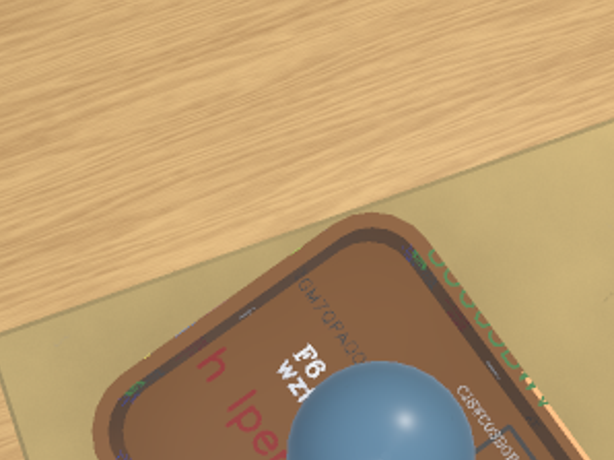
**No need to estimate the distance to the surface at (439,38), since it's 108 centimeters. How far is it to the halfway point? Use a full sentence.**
Going by the figure you gave, it's 54 centimeters.

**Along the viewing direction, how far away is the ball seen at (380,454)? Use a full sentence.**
Relative to the camera, the ball seen at (380,454) sits at a depth of 29 centimeters.

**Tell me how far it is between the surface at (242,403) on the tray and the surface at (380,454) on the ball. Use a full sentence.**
Measured in 3D, the distance from the surface at (242,403) on the tray to the surface at (380,454) on the ball is 7 centimeters.

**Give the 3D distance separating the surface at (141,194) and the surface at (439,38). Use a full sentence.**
In the real scene, the surface at (141,194) and the surface at (439,38) are separated by 32 centimeters, point to point.

